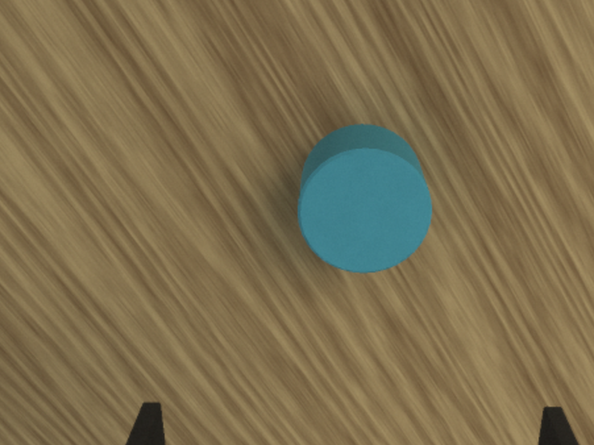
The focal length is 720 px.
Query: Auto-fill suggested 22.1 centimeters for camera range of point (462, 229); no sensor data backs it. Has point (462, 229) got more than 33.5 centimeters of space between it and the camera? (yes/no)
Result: No.
